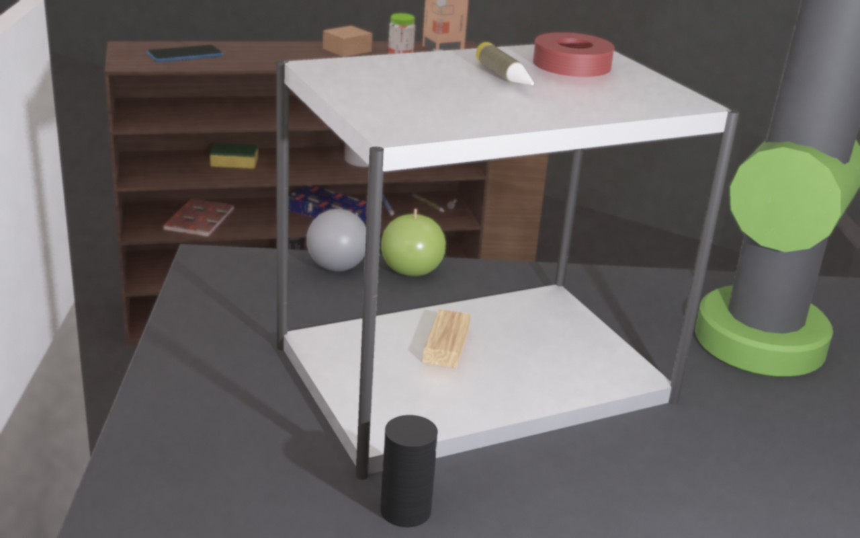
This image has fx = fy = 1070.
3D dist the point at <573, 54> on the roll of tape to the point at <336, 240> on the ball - 34.4 cm.
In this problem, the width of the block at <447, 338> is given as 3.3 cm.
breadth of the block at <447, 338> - 3.3 cm.
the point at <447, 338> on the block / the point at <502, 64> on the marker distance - 26.1 cm.
